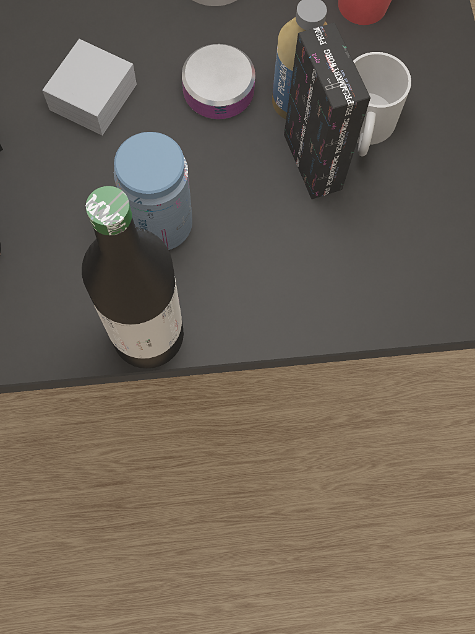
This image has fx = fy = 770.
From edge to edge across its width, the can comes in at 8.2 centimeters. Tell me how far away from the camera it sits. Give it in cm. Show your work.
Real size ≈ 8.2 cm (your figure)
Endpoints: (182, 81), (254, 81)
Size in pixels = 254 − 182 = 72 px
Depth = focal length × real size / size in pixels = 770 × 8.2 / 72 = 87.7 cm
